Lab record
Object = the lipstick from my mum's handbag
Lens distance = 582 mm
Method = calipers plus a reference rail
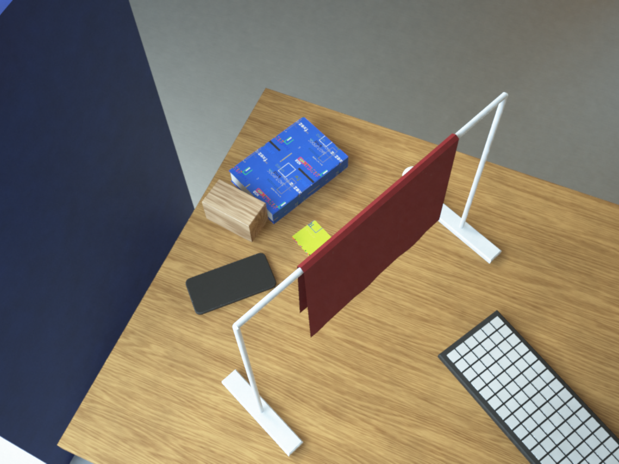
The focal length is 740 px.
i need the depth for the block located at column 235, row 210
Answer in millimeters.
The distance from the camera to the block located at column 235, row 210 is 1275 mm.

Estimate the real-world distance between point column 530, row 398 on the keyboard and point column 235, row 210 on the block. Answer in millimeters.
The vector from point column 530, row 398 on the keyboard to point column 235, row 210 on the block has a length of 573 mm.

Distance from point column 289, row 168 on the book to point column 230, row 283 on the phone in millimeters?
In the real scene, point column 230, row 283 on the phone and point column 289, row 168 on the book are separated by 241 mm, point to point.

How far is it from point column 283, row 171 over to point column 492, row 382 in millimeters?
In the real scene, point column 283, row 171 and point column 492, row 382 are separated by 516 mm, point to point.

